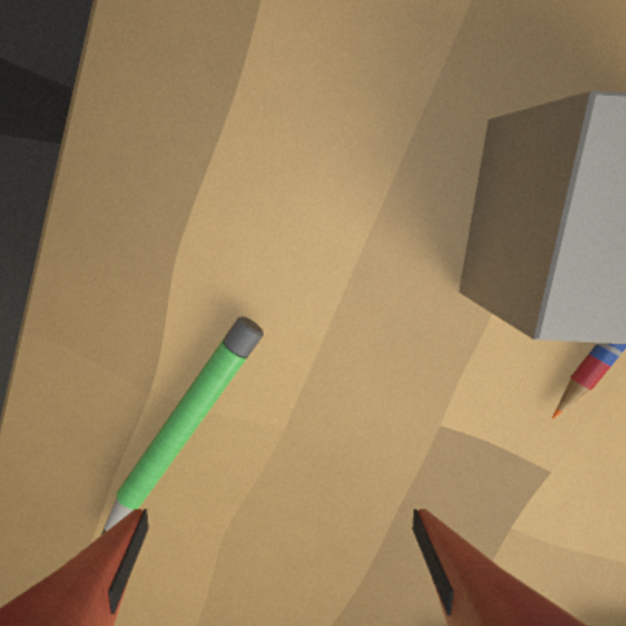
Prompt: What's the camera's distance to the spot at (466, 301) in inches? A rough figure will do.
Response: 7 inches

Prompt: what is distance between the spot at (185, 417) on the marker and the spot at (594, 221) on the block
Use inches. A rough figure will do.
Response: 6 inches

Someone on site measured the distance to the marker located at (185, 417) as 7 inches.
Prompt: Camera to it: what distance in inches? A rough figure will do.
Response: 7 inches

